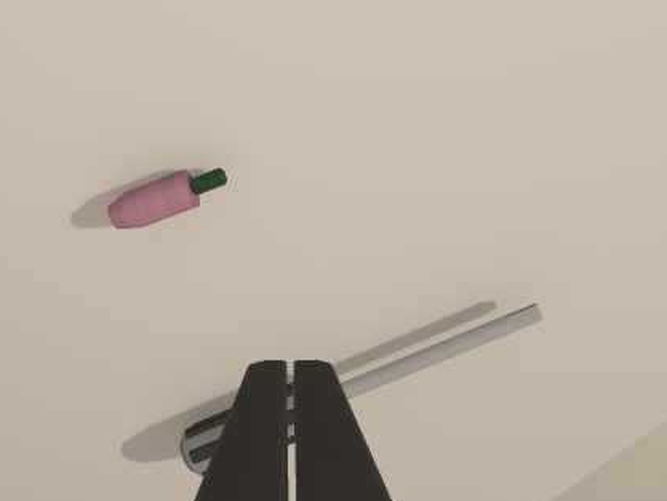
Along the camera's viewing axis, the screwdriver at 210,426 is 27.1 cm out.
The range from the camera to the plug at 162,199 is 21.2 cm.
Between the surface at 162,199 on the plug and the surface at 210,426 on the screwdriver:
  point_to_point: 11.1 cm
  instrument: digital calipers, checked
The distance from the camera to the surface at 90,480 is 32.4 cm.
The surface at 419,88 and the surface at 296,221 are 6.2 cm apart.
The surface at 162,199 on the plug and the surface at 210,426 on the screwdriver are 11.1 cm apart.
